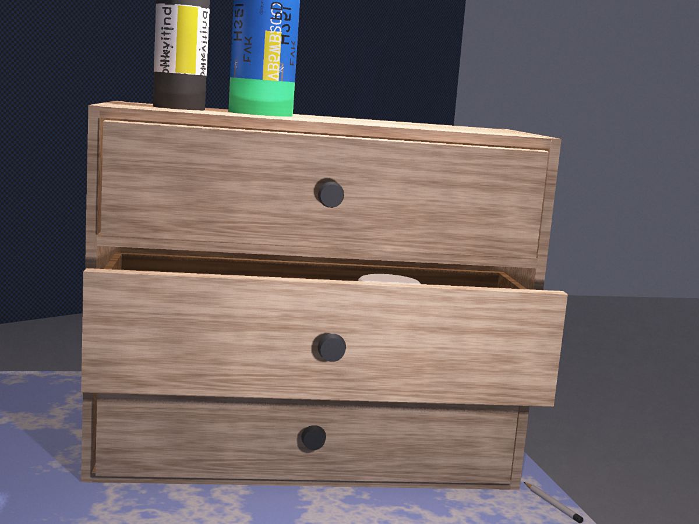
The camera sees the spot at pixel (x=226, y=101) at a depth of 202.4 inches.
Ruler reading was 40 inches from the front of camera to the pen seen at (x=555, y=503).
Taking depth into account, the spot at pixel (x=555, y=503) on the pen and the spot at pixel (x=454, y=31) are 223.6 inches apart.
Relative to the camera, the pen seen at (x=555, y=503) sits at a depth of 40 inches.
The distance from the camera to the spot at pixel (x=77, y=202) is 179.1 inches.
